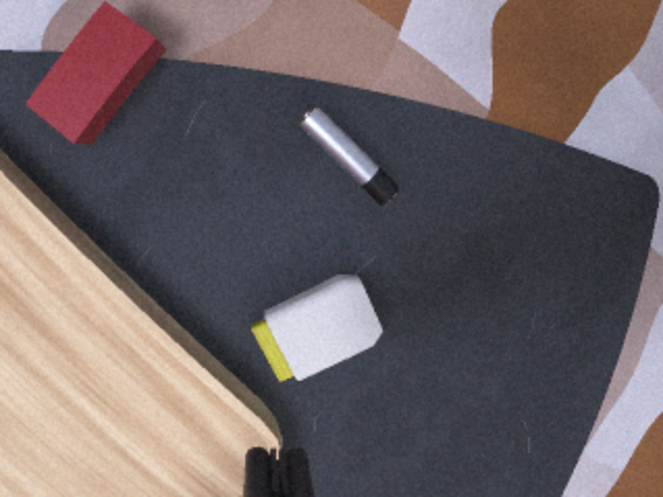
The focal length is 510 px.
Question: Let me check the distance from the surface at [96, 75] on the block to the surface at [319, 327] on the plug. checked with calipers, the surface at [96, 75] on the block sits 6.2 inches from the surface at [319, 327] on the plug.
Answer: 6.2 inches.

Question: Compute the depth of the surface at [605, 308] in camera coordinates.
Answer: 11.3 inches.

